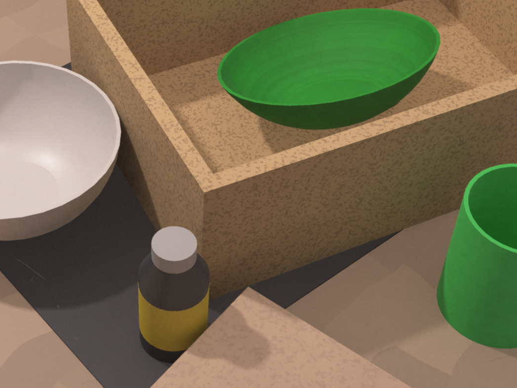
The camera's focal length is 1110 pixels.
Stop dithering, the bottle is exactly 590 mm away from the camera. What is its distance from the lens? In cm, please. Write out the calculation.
Distance from the camera = 59.0 cm, as given
No estimate is needed, so the answer is 59.0 cm.
